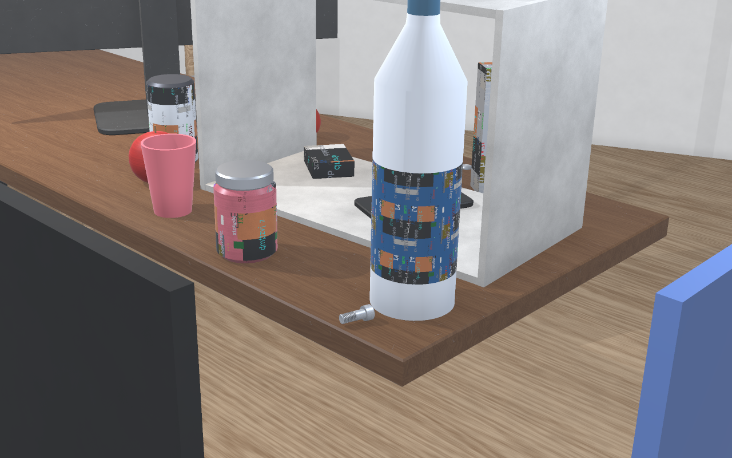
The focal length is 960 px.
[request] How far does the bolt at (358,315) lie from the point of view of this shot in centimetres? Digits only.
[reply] 93.8
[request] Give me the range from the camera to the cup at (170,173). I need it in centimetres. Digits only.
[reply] 115.9
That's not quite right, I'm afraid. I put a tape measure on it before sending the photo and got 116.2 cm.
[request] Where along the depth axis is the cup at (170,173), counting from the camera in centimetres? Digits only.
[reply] 116.2
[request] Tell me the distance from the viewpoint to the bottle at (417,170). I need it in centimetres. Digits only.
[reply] 89.2
